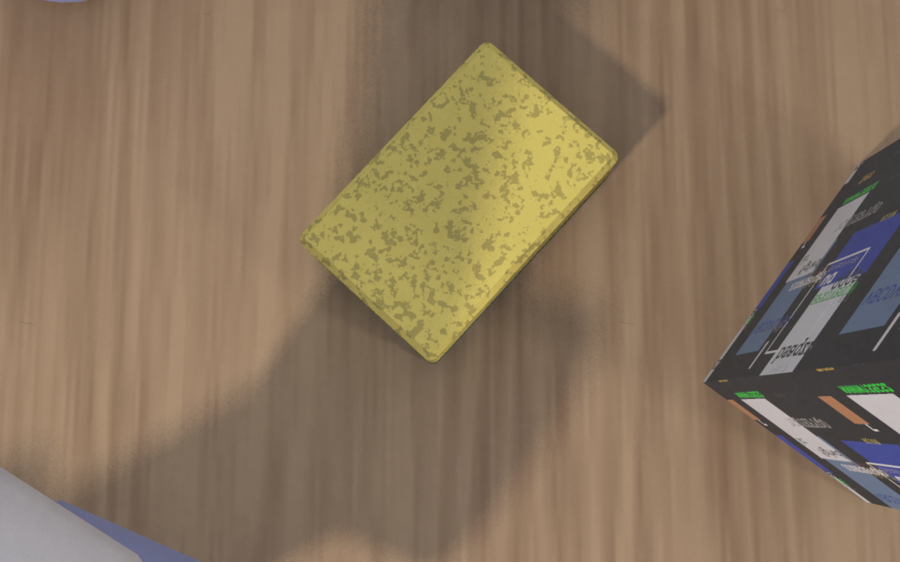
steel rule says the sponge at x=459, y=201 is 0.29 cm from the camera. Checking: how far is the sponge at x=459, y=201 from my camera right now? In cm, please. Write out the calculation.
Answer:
0.29 cm can't be right, so I'll go by the picture.
Actual size ~ 8.6 cm
Edges: (365, 303), (553, 98)
Size in pixels = sqrt((553 - 365)**2 + (303 - 98)**2) = 278 px
Focal length ~ 960 px
Depth = focal length * actual size / size in pixels = 960 * 8.6 / 278 = 29.7 cm
